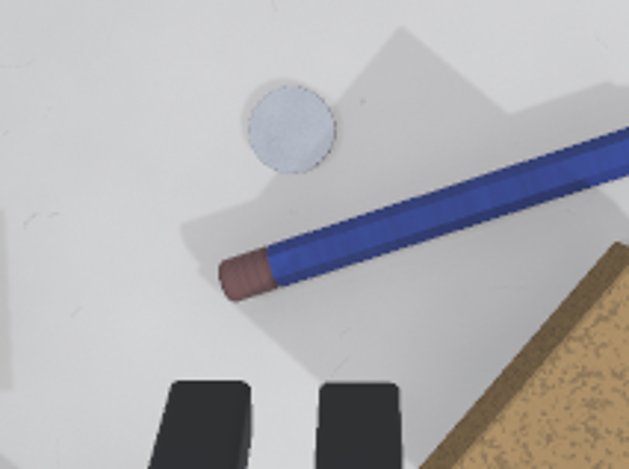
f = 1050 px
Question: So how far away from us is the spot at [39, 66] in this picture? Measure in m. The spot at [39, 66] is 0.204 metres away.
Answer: 0.204 metres.

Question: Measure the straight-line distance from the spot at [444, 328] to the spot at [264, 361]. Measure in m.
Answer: 0.034 metres.

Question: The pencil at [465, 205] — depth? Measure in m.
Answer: 0.184 metres.

